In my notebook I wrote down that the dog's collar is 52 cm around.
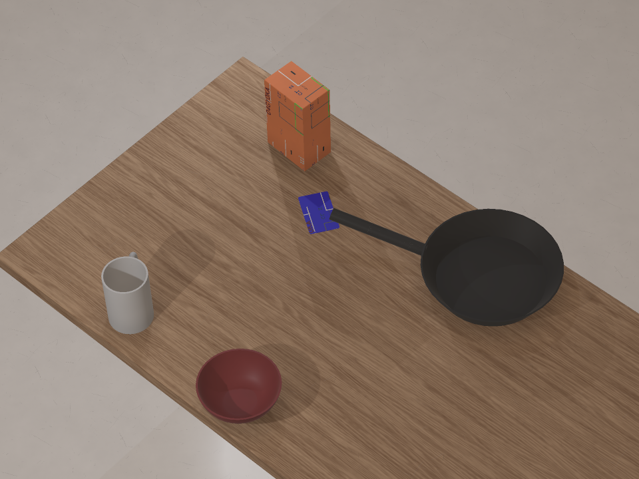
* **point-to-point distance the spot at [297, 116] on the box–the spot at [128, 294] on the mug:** 45 cm.
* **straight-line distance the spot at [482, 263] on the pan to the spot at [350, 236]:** 23 cm.
